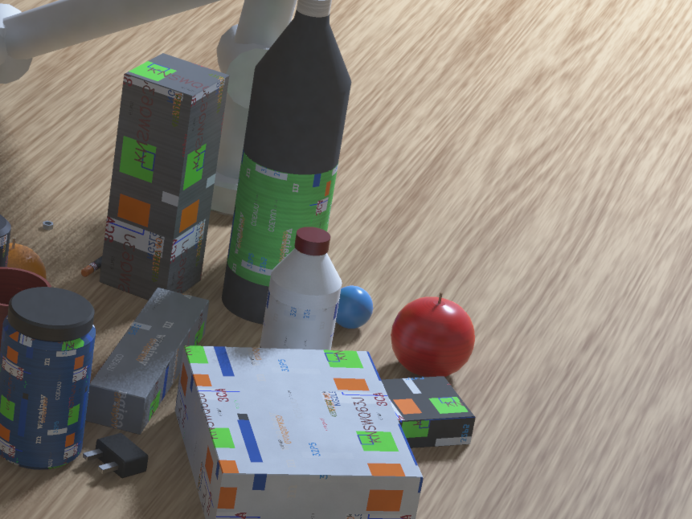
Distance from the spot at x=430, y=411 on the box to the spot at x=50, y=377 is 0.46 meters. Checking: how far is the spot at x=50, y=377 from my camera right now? ~2.53 meters
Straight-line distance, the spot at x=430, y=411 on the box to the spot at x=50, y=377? 0.46 meters
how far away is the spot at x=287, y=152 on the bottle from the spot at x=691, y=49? ~1.37 meters
